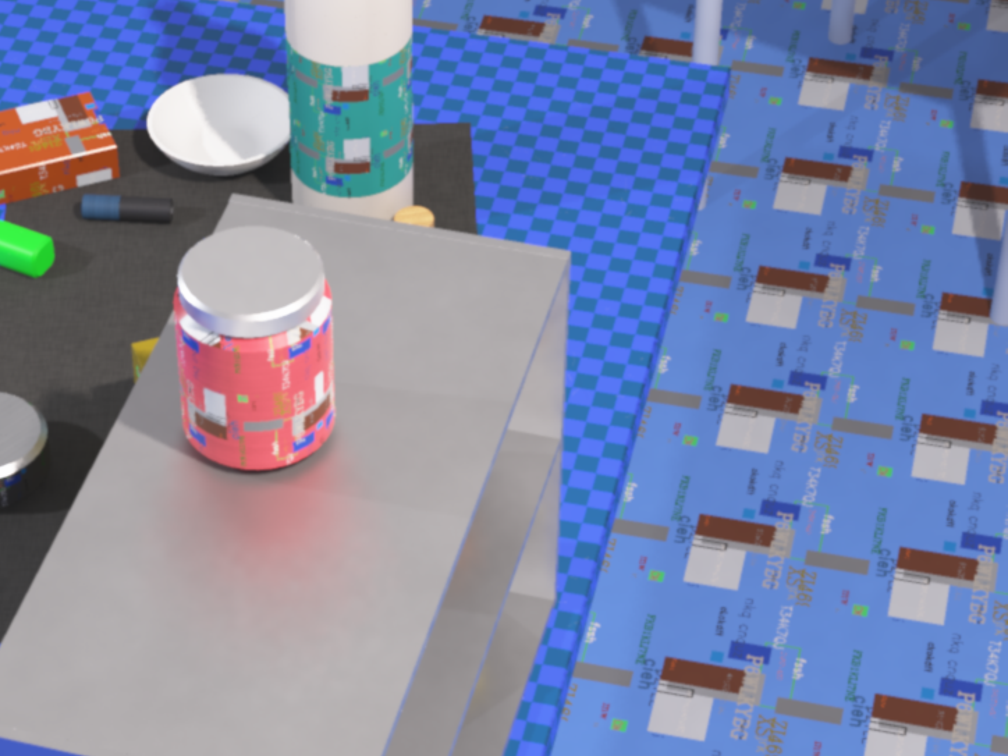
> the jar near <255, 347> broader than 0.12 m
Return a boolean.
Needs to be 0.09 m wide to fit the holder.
false
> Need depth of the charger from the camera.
about 2.08 m
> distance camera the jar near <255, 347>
about 1.46 m
